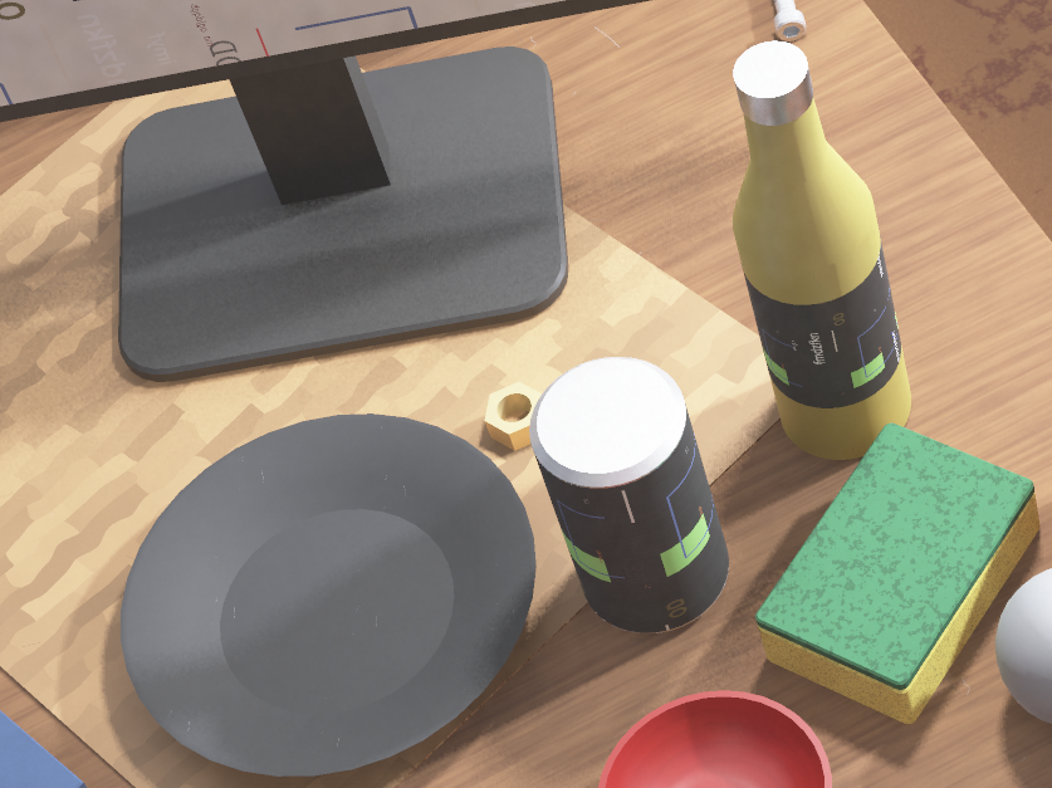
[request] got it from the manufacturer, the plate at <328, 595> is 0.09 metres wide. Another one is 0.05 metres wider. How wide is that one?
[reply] 0.14 metres
